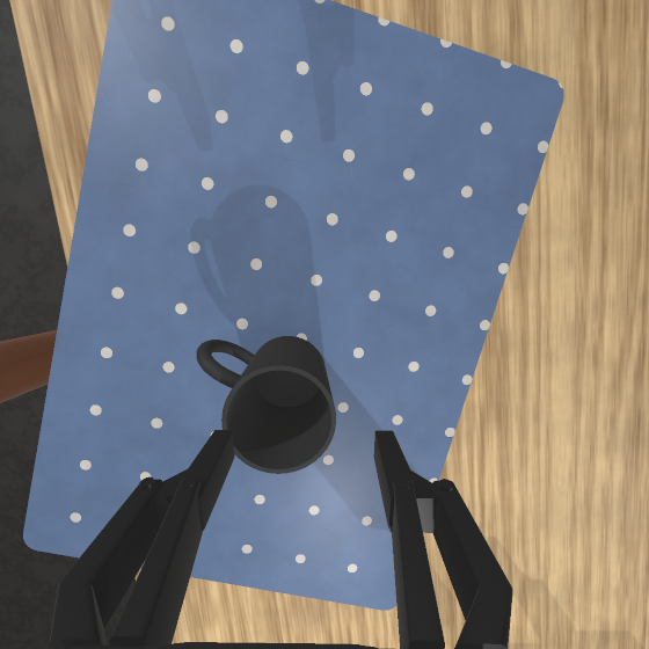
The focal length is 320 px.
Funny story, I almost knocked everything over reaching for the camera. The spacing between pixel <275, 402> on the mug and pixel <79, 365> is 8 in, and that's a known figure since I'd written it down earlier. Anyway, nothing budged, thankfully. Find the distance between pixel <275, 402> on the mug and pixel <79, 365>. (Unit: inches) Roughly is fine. 8
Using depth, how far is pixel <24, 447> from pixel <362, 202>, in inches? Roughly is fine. 56
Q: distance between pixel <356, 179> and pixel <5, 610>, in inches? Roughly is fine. 74
